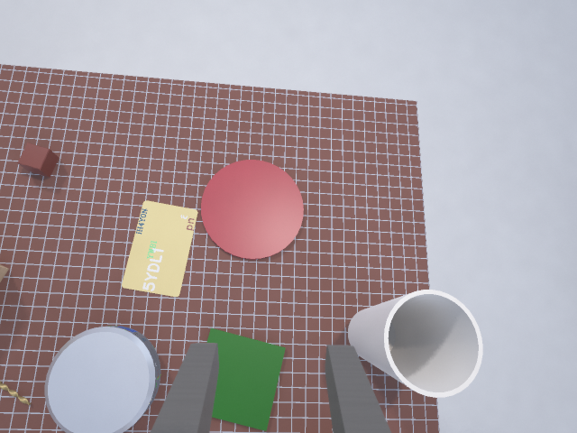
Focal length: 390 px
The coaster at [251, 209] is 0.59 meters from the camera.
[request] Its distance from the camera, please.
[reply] 0.59 meters.
